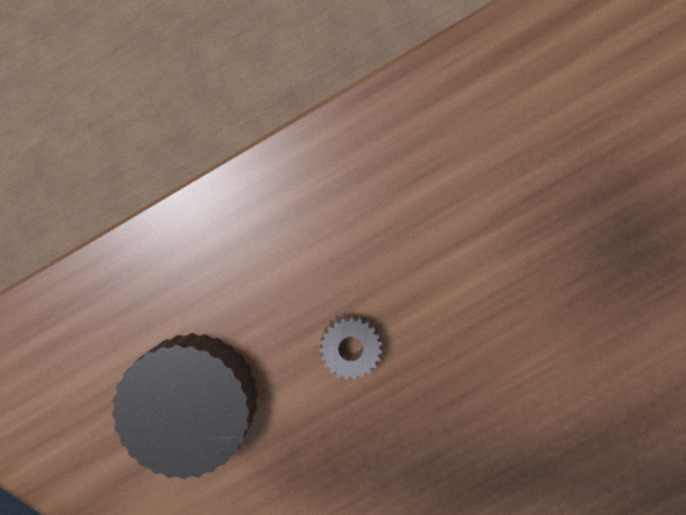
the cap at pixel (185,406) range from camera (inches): 9
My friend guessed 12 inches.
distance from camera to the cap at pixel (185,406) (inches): 9
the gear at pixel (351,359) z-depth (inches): 9.2
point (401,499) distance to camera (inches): 9.8
